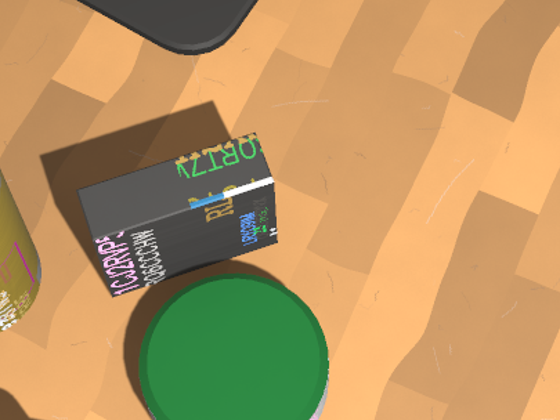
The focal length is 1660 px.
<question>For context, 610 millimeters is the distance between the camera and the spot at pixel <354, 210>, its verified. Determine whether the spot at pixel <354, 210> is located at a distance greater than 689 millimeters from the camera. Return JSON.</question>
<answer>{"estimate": false}</answer>
